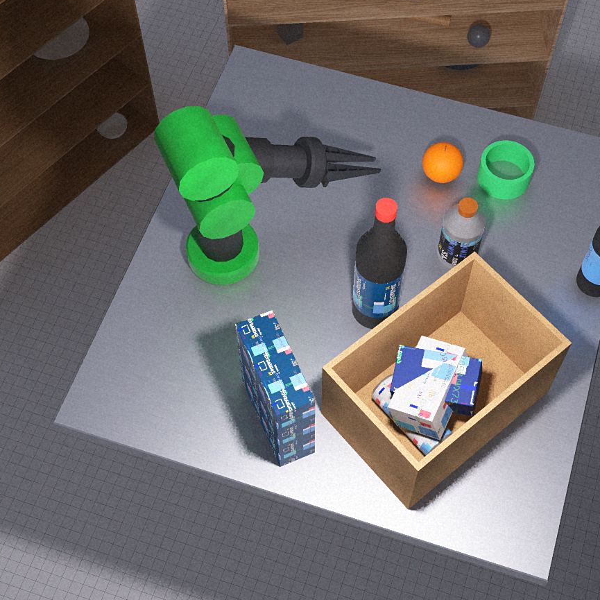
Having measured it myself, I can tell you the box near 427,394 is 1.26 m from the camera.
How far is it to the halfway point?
0.63 m
